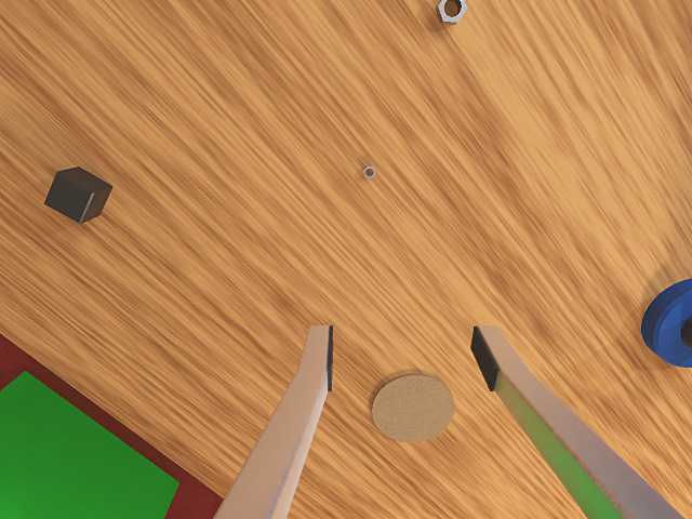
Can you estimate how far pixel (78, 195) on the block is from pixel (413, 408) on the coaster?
373 mm

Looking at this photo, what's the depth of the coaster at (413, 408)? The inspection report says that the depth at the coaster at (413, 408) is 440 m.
It looks closer to 439 mm, so I'd double-check that 440 m.

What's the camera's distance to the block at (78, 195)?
331 mm

